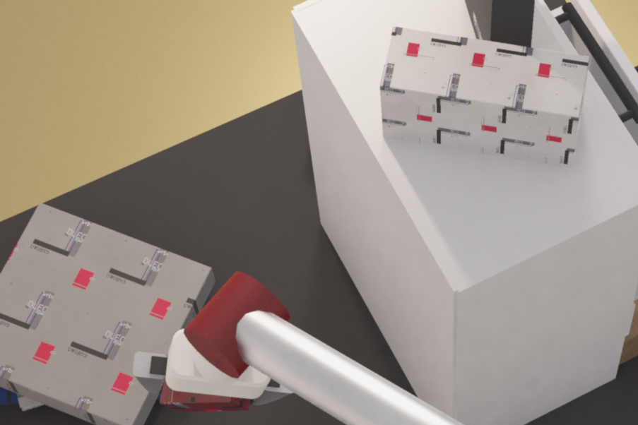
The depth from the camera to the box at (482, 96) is 1.58 meters.
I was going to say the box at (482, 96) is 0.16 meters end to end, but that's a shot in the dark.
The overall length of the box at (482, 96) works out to 0.17 meters.
